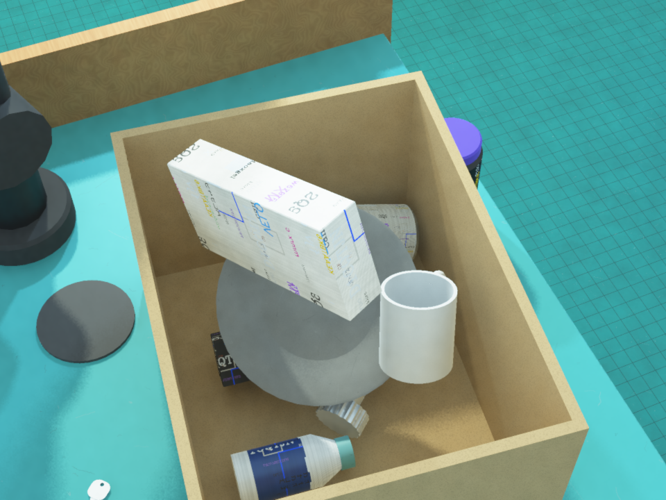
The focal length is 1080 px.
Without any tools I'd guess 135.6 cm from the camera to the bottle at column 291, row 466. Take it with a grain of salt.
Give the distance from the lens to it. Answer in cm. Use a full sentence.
The bottle at column 291, row 466 has a depth from the camera of 97.9 cm.

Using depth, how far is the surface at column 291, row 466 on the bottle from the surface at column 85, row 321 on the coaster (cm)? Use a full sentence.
A straight line from the surface at column 291, row 466 on the bottle to the surface at column 85, row 321 on the coaster would be 29.2 cm long.

